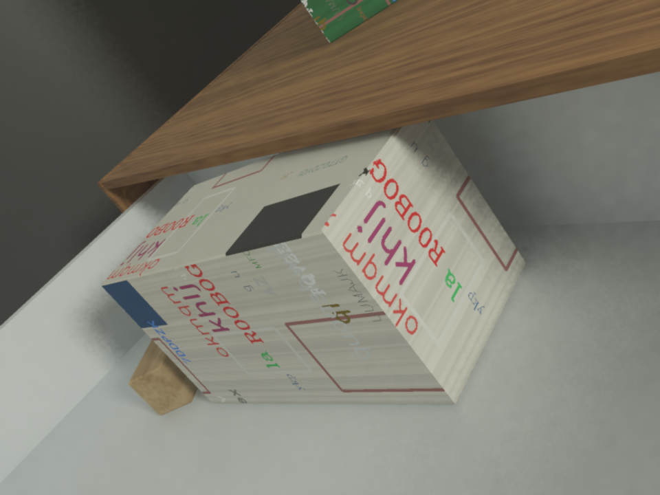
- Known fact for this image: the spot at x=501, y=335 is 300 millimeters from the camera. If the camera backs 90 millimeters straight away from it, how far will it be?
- 390 millimeters.
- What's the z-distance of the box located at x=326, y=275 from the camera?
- 267 millimeters.
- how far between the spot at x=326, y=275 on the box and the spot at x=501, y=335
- 79 millimeters.
